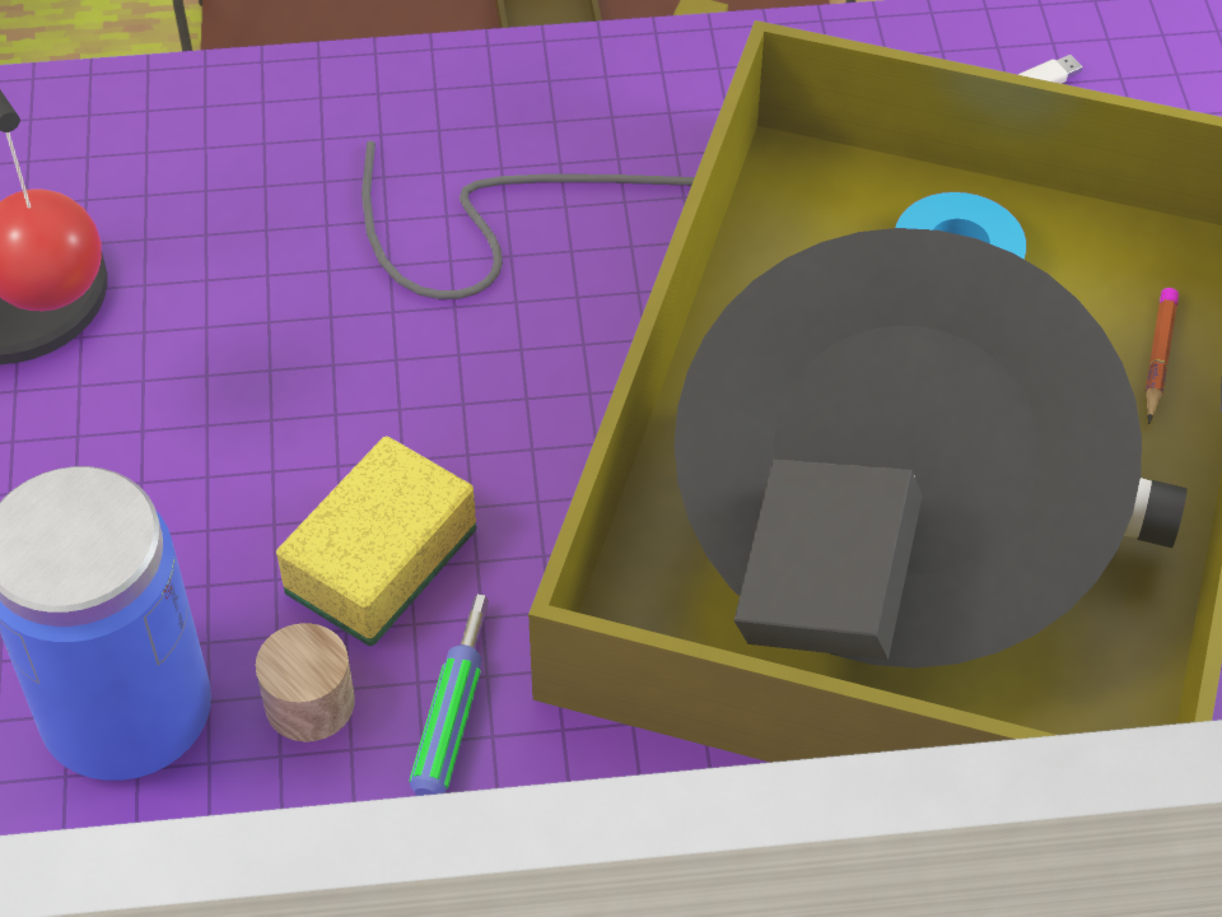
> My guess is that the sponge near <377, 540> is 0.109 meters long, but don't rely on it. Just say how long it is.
The longest visible dimension of the sponge near <377, 540> is 0.092 meters.
